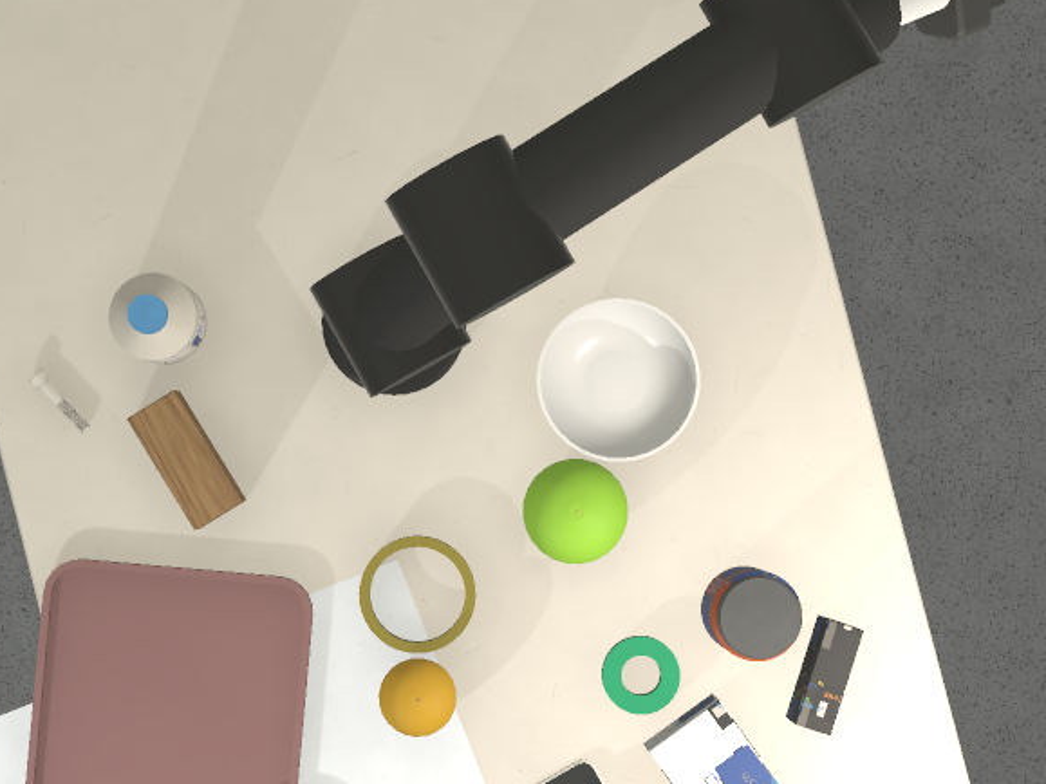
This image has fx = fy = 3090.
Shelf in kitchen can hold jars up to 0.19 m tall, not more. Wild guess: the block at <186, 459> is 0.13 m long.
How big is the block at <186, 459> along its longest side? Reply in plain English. I'd put the block at <186, 459> at 0.1 m.
